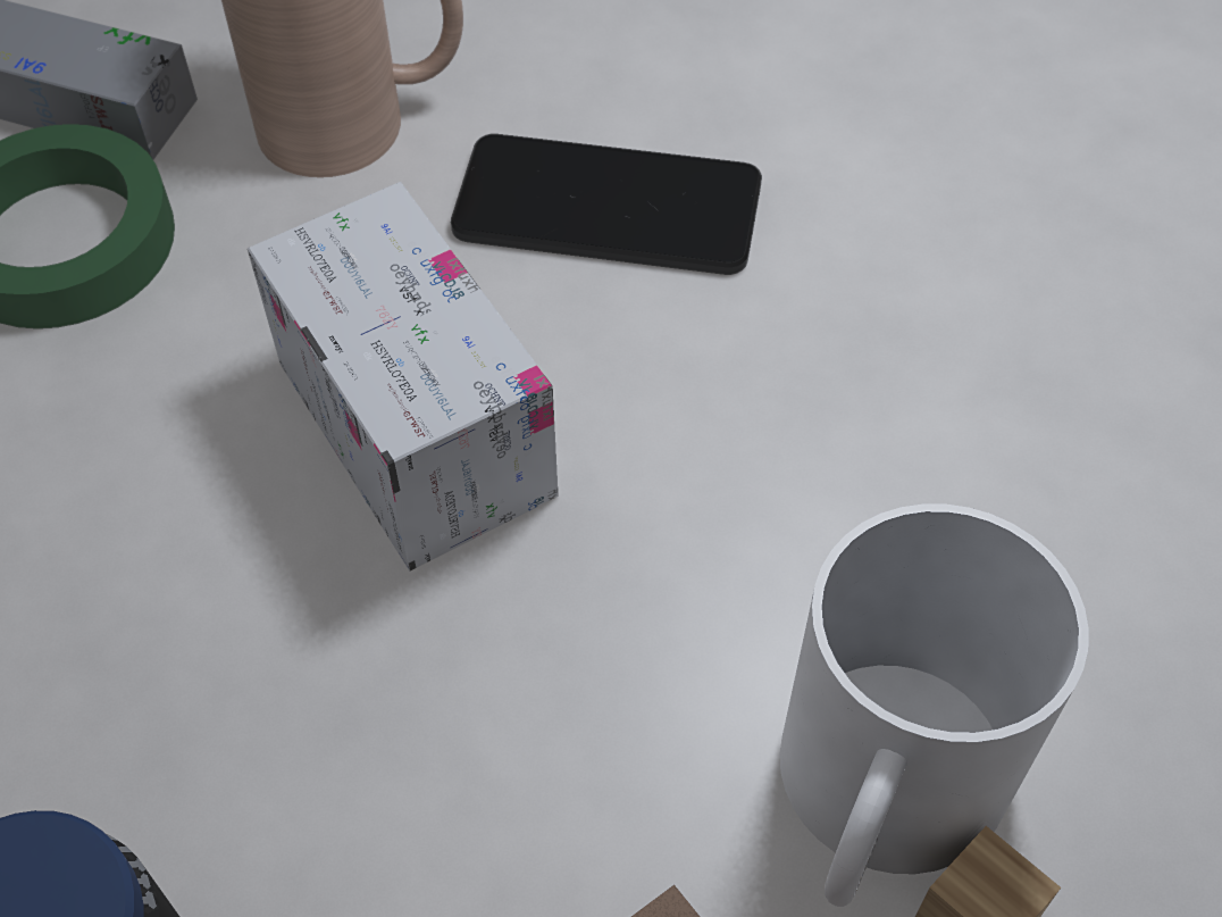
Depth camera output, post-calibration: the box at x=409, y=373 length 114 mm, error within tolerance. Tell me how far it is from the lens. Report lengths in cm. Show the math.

Physical span ≈ 11.4 cm (given)
Edges: (318, 218), (507, 520)
Span in the image = √((507 - 318)² + (520 - 218)²) = 356 px
Focal length ≈ 1550 px
Distance = focal length × physical span / span in the image = 1550 × 11.4 / 356 = 49.6 cm
